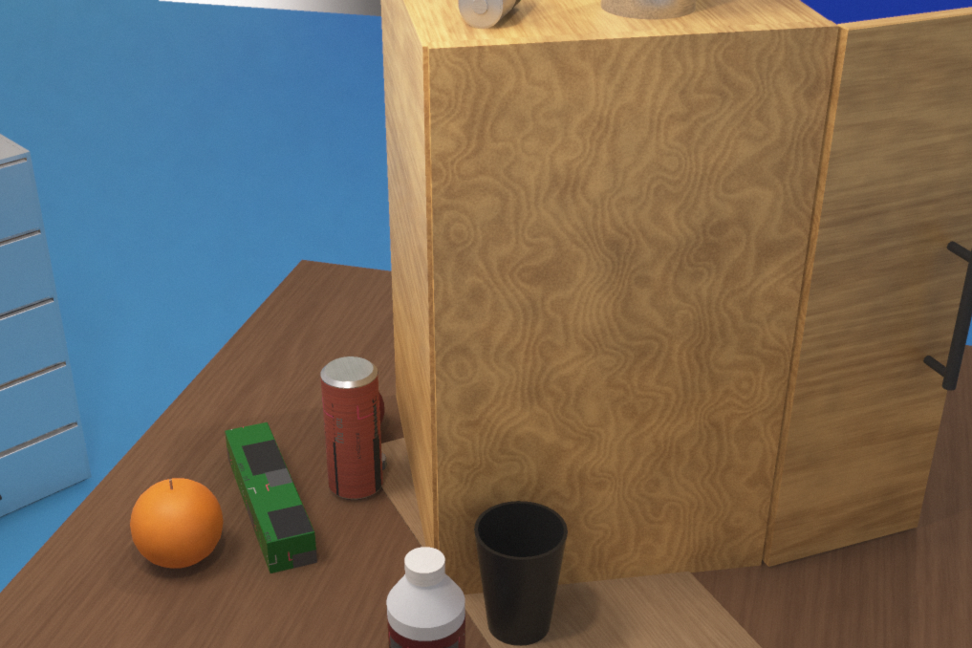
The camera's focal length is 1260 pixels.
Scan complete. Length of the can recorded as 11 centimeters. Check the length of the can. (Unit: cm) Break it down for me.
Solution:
Actual size = 11.0 cm (given)
Answer: 11.0 cm
